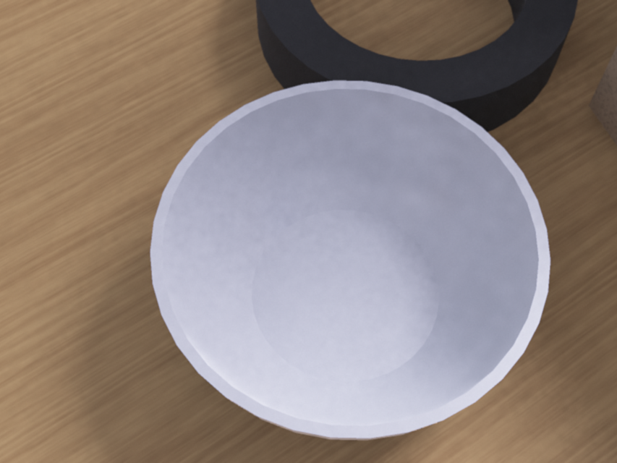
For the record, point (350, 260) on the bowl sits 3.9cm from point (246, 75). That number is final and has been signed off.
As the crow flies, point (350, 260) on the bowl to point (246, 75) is 3.9cm.
